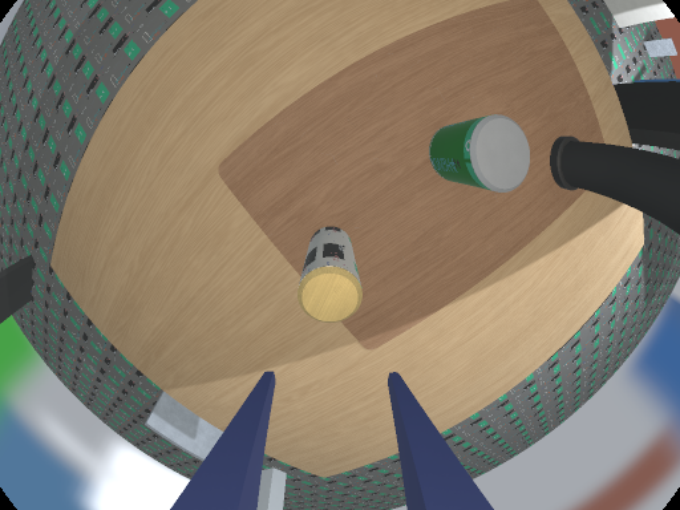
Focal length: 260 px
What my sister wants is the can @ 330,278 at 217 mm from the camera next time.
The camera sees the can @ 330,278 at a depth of 196 mm.
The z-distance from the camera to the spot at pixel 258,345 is 385 mm.
